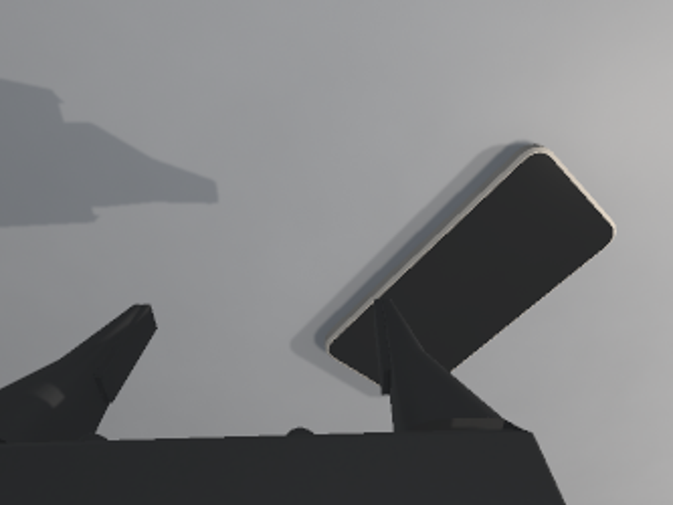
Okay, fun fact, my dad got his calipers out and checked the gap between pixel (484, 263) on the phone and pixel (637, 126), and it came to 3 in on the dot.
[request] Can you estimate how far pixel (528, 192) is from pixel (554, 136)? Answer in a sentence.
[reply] A straight line from pixel (554, 136) to pixel (528, 192) would be 0.9 in long.
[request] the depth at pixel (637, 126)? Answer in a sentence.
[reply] Measured from the camera, pixel (637, 126) is 6.1 in away.
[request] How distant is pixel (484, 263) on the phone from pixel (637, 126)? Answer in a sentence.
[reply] Pixel (484, 263) on the phone and pixel (637, 126) are 3 in apart.
